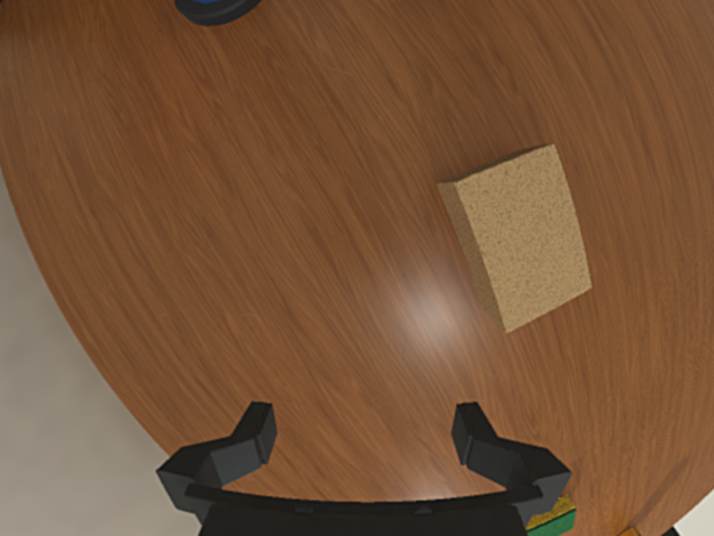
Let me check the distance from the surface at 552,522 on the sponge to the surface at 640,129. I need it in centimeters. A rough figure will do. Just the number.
53
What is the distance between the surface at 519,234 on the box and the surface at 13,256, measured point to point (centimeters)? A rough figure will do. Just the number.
65
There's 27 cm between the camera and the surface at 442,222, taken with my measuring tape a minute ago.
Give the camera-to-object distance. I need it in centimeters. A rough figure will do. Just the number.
27
